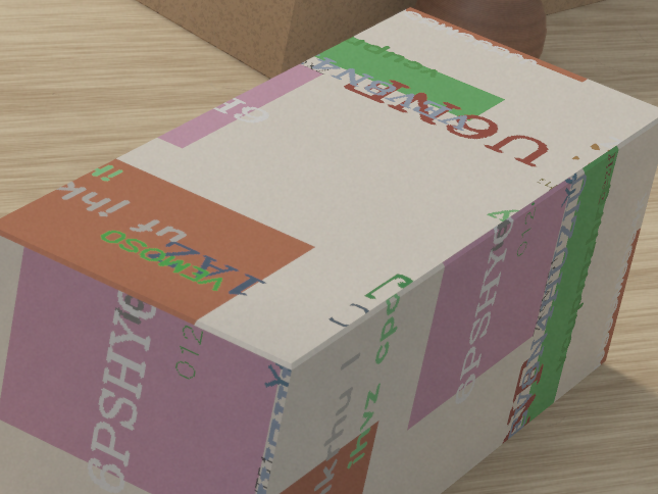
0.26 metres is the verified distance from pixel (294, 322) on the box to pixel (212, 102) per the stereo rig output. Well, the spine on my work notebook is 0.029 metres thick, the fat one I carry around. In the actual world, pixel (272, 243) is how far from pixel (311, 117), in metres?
0.065 metres.

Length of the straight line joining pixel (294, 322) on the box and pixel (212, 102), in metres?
0.26 metres.

